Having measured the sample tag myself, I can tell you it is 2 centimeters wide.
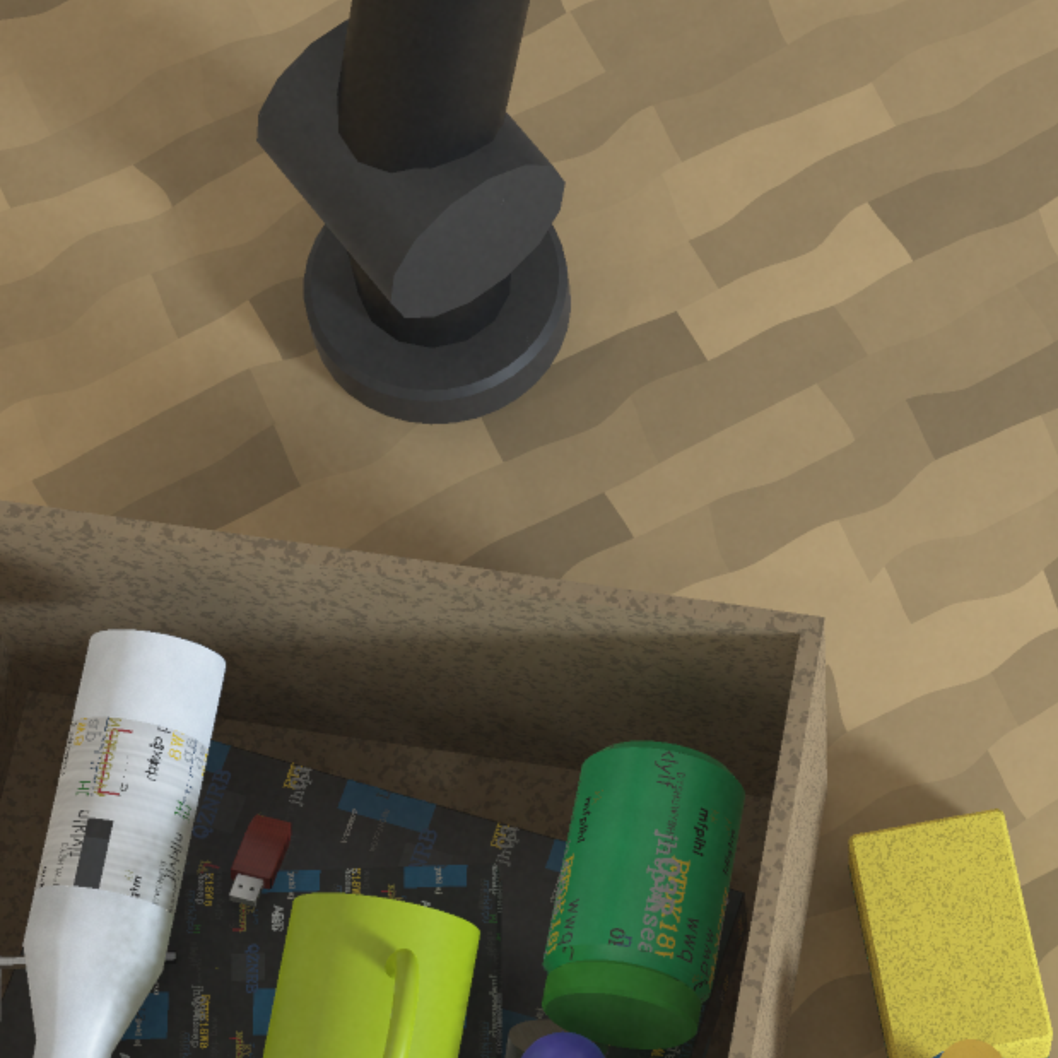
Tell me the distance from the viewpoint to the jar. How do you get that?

Actual span ~ 7.2 cm
Edges: (559, 878), (724, 910)
Apparent span = sqrt((724 - 559)**2 + (910 - 878)**2) = 168 px
Focal length ~ 3950 px
Depth = focal length * actual span / apparent span = 3950 * 7.2 / 168 = 169.3 cm
